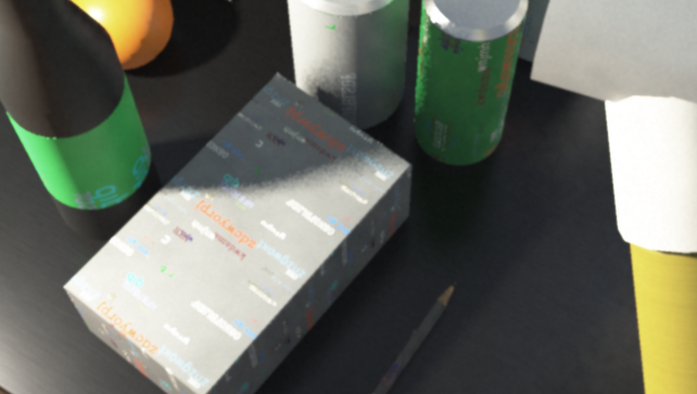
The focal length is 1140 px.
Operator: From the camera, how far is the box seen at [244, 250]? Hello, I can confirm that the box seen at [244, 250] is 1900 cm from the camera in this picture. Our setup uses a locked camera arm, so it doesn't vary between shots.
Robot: I think there's been a mix-up: it looks like 58.5 cm, not 1900 cm.
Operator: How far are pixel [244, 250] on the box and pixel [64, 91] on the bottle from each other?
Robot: 12.2 cm
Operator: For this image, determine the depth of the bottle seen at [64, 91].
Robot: 52.9 cm
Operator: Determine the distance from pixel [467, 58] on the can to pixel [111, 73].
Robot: 17.6 cm
